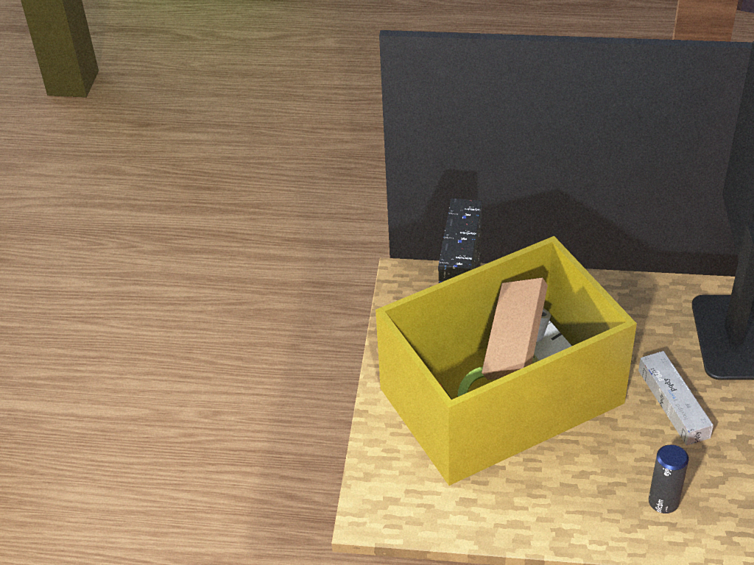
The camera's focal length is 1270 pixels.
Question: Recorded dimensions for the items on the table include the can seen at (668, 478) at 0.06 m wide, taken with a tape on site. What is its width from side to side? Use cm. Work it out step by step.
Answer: Physical size ≈ 6.0 cm (your figure)
Answer: 6.0 cm
